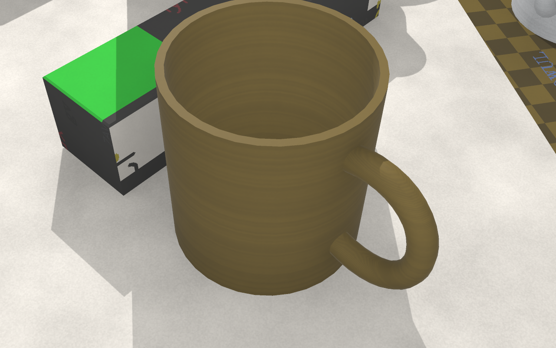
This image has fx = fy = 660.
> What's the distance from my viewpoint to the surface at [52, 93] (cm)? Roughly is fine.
About 27 cm.
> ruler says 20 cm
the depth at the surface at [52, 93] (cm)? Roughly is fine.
20 cm.
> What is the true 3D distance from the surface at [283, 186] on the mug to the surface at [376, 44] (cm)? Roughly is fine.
About 5 cm.
